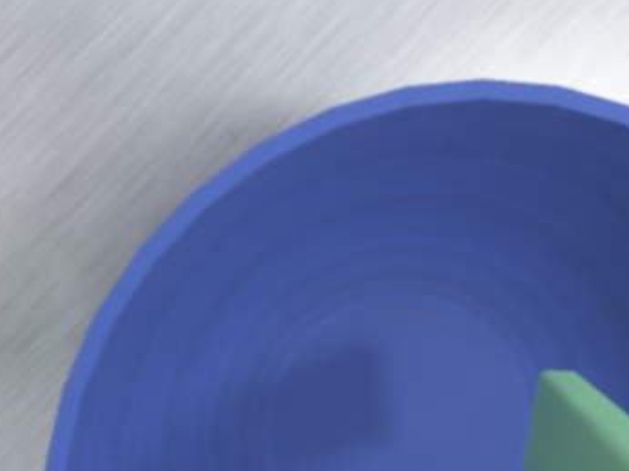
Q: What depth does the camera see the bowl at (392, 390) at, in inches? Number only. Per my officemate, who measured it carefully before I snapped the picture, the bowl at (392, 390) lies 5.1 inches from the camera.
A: 5.1
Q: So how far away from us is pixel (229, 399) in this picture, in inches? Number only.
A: 4.8
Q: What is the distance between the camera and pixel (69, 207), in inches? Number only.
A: 4.7
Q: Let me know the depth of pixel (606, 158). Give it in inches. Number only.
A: 4.1
